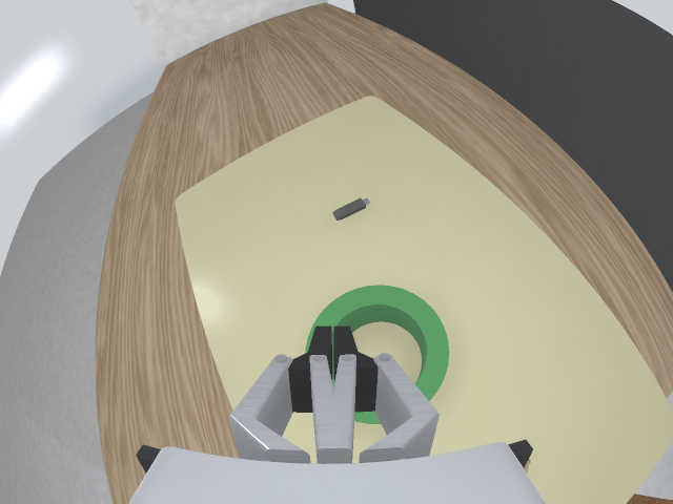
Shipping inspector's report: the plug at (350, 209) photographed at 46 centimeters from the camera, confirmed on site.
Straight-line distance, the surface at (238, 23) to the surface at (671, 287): 216 centimeters.
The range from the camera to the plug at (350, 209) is 46 centimeters.
